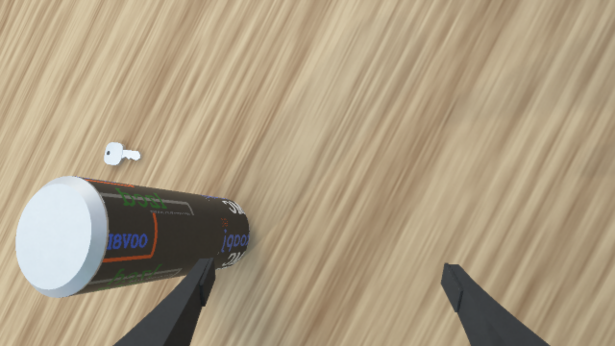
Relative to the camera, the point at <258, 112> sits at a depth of 0.29 meters.
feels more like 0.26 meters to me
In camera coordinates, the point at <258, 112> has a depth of 0.29 meters.
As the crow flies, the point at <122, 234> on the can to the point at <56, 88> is 0.29 meters.
